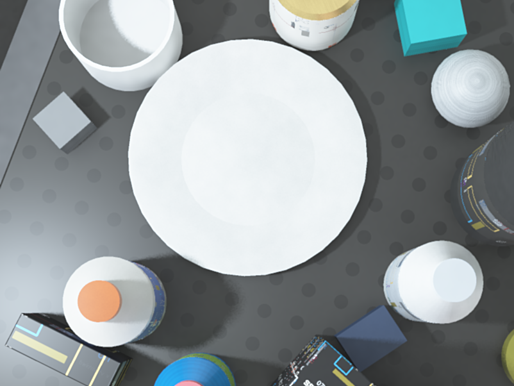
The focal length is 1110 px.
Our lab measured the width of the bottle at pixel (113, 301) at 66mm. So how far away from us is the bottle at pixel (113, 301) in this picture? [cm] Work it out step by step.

Physical size = 6.6 cm (as stated)
Edges: (105, 257), (122, 343)
Size in pixels = √((122 − 105)² + (343 − 257)²) = 88 px
Distance = focal length × physical size ÷ size in pixels = 1110 × 6.6 ÷ 88 = 83.2 cm
